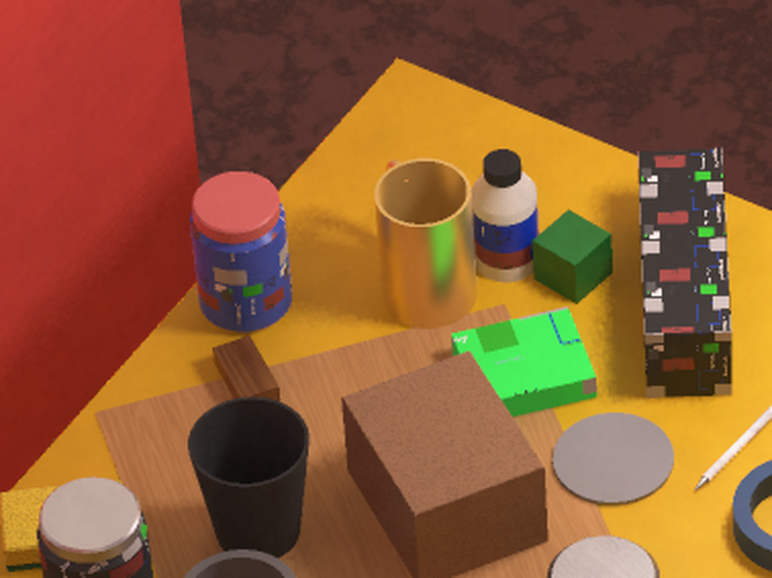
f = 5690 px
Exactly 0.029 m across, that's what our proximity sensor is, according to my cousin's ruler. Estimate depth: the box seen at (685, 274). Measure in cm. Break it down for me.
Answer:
Actual span ≈ 6.6 cm
Endpoints: (642, 274), (727, 271)
Span in pixels = √((727 - 642)² + (274 - 271)²) = 85 px
Distance from the camera = focal length · actual span / span in pixels = 5690 · 6.6 / 85 = 441.8 cm
